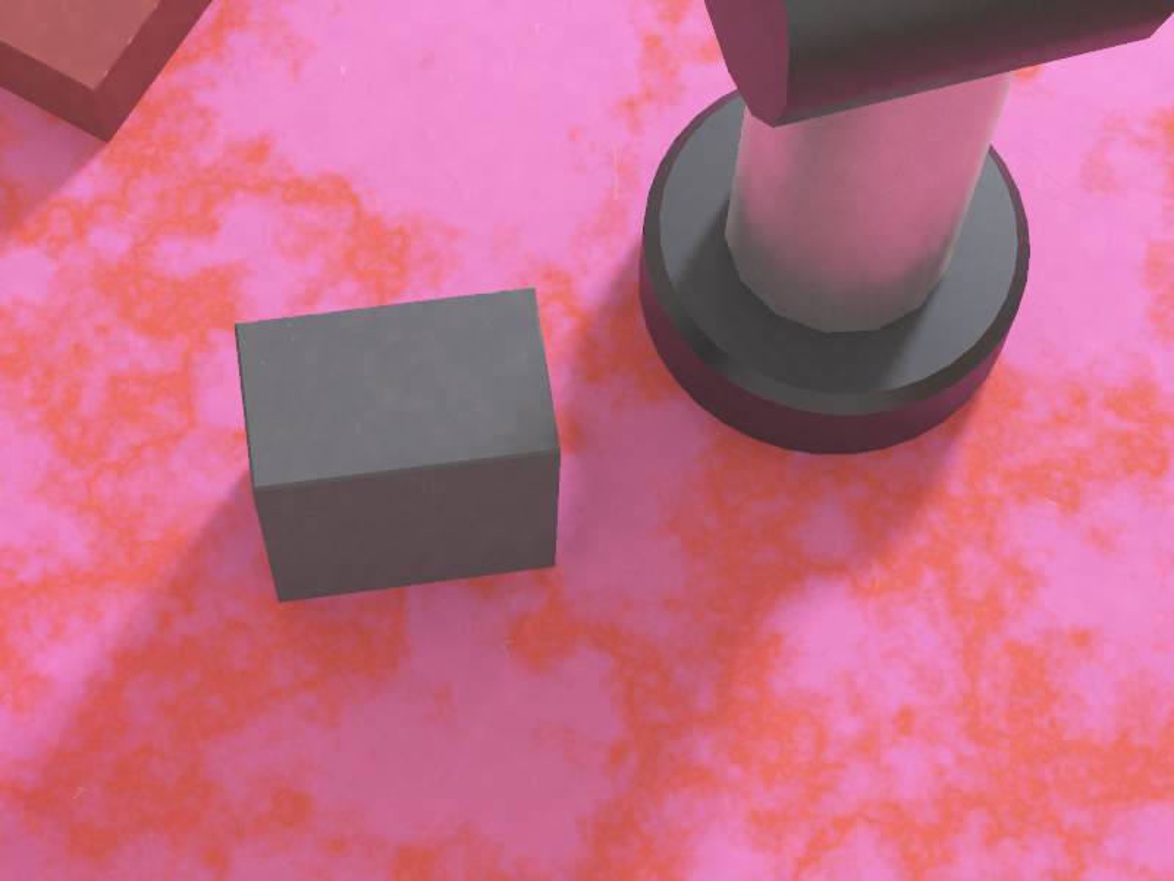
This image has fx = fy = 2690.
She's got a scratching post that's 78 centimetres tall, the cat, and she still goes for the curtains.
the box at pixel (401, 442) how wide Close to 7.1 centimetres.
